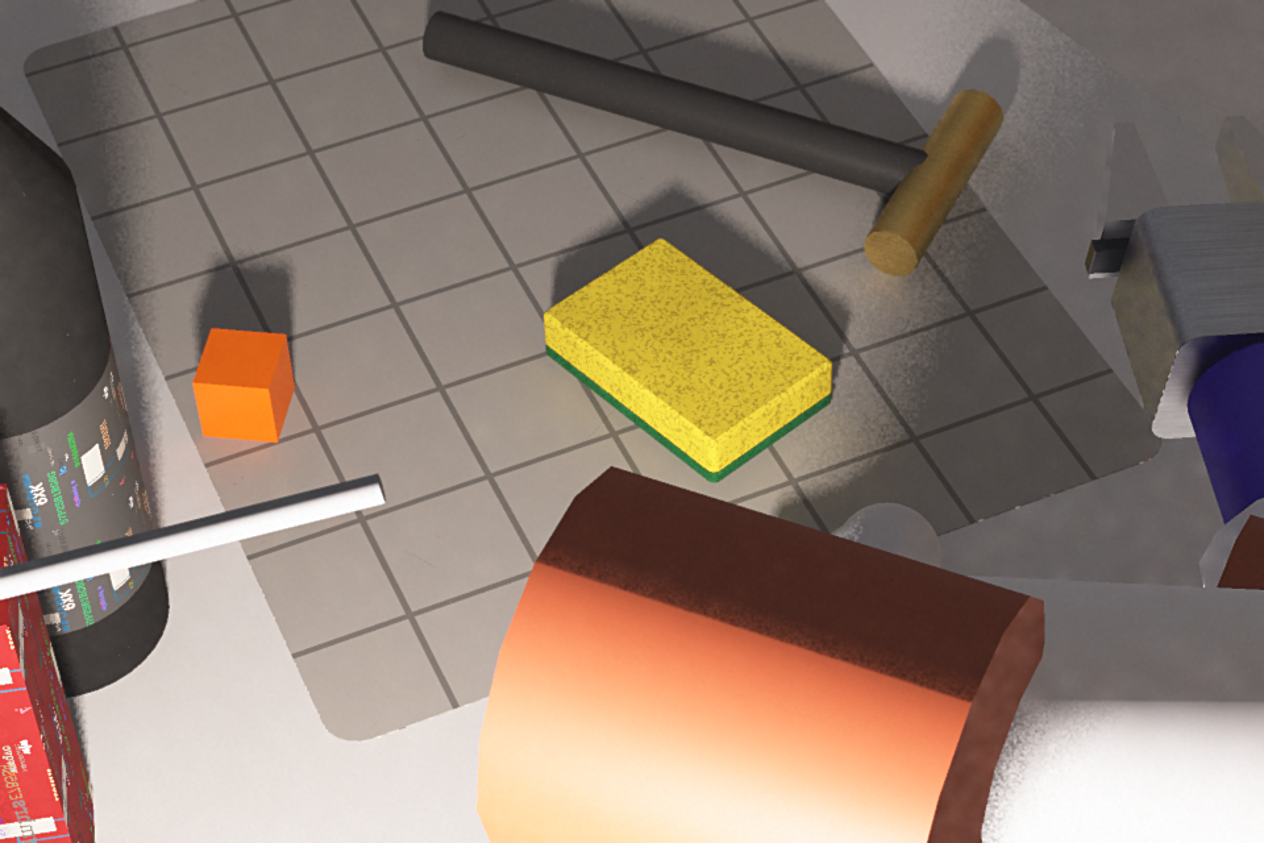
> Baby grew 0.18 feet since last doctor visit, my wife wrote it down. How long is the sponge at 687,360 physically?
Approximately 0.4 feet.
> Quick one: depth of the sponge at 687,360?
Approximately 4.2 feet.
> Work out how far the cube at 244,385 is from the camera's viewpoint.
Approximately 4.1 feet.
